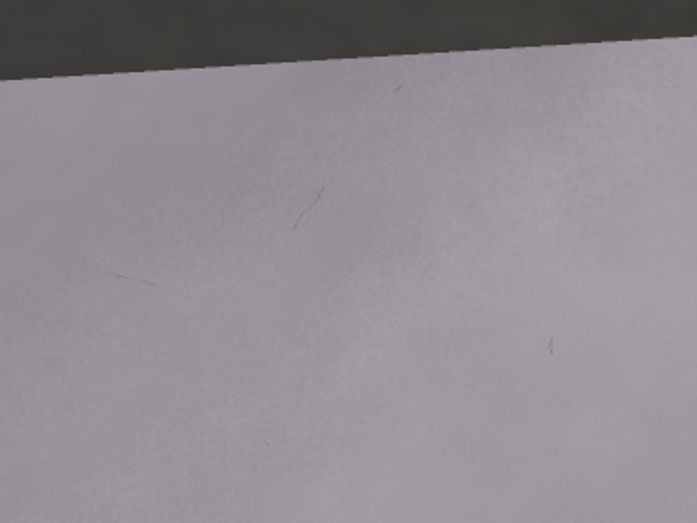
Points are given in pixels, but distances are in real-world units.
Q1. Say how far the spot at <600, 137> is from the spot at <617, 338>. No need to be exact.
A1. 0.05 m

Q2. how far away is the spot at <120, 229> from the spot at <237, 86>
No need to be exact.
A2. 0.05 m

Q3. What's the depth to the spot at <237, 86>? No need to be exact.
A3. 0.26 m

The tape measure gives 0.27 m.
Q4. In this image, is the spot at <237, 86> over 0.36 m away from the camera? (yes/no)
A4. no

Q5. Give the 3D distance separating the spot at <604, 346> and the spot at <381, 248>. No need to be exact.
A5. 0.06 m

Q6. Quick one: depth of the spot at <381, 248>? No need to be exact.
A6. 0.22 m

